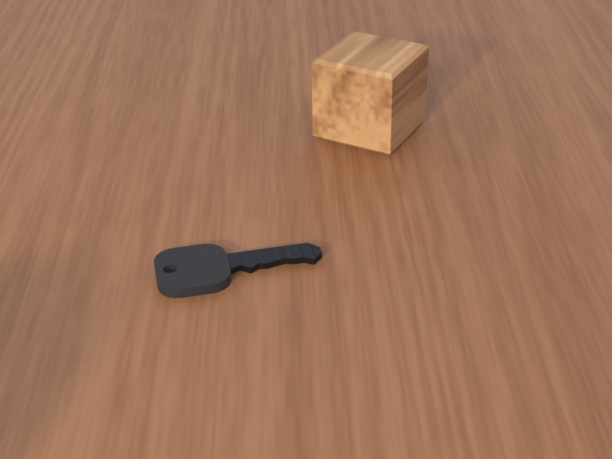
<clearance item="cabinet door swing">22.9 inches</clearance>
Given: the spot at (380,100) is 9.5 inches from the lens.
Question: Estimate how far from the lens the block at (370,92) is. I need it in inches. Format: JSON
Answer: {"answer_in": 9.5}

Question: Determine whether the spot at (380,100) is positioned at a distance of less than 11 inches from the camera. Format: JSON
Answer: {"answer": true}

